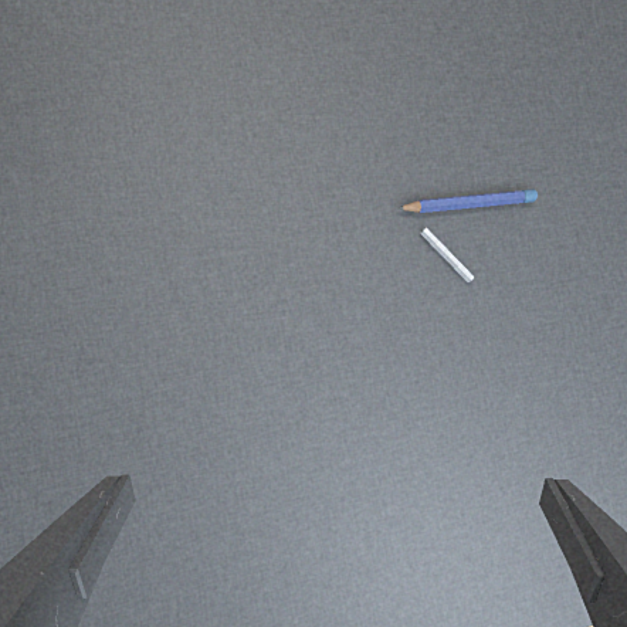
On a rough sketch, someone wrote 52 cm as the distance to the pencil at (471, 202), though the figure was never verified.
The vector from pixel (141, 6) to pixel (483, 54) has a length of 26 cm.
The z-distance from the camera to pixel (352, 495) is 34 cm.
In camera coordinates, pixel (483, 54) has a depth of 40 cm.
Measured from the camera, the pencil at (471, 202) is 37 cm away.
